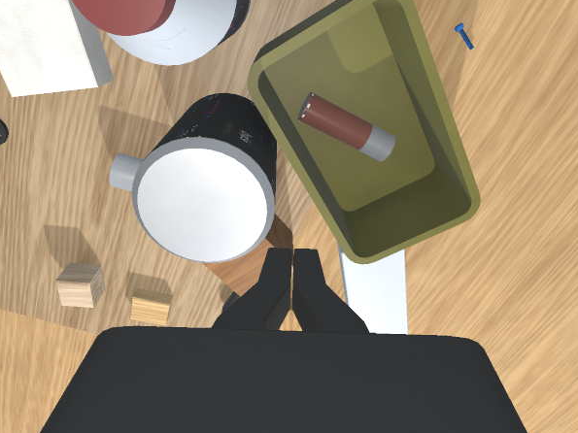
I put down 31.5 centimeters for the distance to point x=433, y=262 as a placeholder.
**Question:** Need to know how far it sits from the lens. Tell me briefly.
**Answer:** 35.4 centimeters or so.

